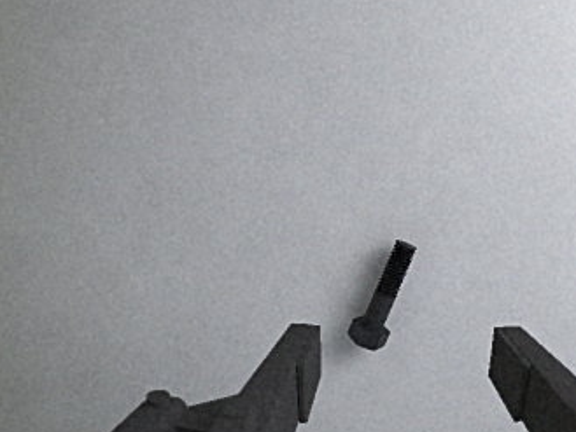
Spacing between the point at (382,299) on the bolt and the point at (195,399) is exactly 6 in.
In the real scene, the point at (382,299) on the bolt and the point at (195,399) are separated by 6 in, point to point.
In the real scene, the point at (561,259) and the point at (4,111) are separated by 16 in, point to point.
